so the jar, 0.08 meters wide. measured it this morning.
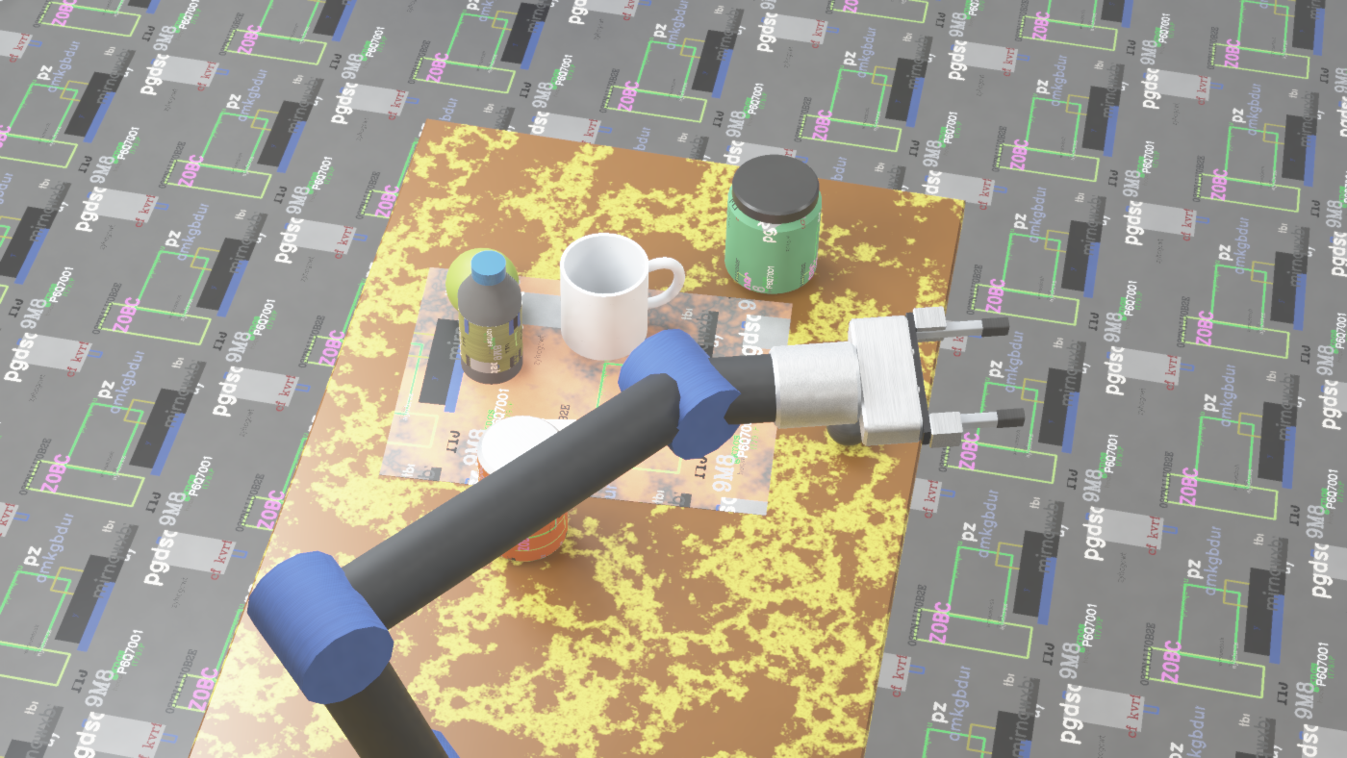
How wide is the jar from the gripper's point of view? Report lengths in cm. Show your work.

True span ≈ 8.0 cm, as given
Answer: 8.0 cm
